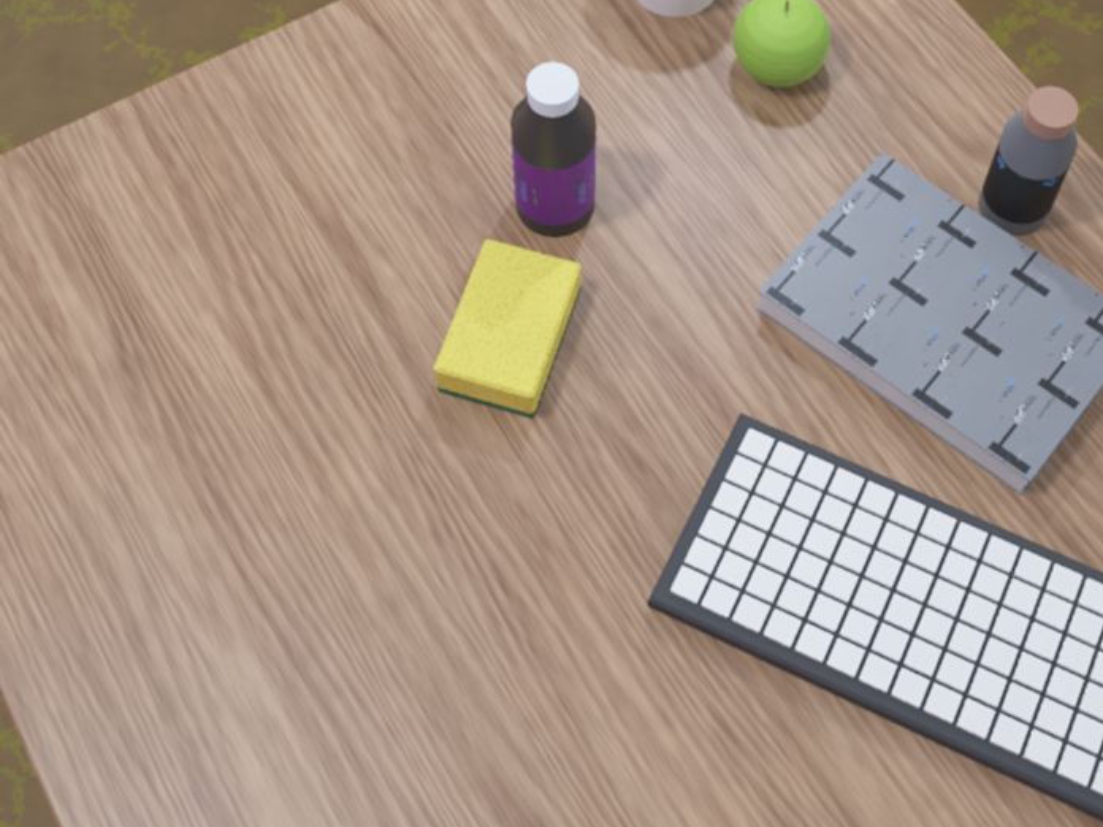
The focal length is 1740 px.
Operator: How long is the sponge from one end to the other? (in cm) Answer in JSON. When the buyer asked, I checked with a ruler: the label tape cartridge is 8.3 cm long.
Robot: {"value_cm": 9.9}
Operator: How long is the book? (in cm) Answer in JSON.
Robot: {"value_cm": 19.7}
